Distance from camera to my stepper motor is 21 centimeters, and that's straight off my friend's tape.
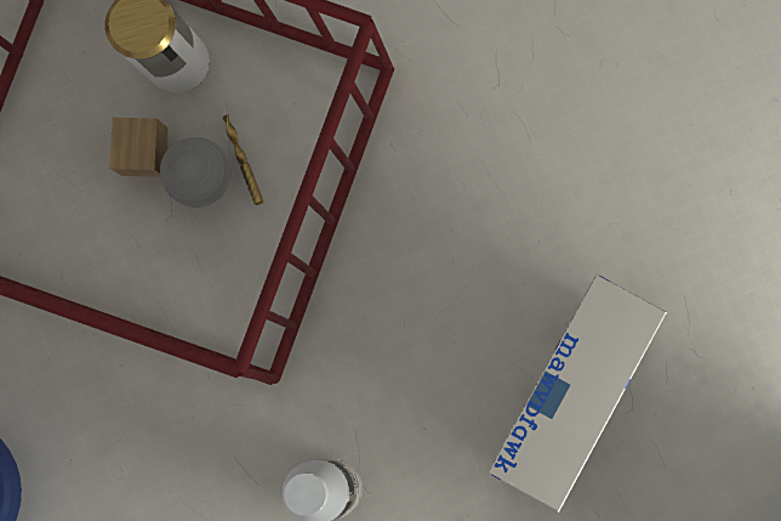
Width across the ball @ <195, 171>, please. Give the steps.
Distance ≈ 134.3 cm
Edge pixels: (160, 172), (231, 172)
Span in pixels = 231 - 160 = 71 px
Focal length ≈ 1690 px
Actual span = distance * span in pixels / focal length = 134.3 * 71 / 1690 = 5.6 cm
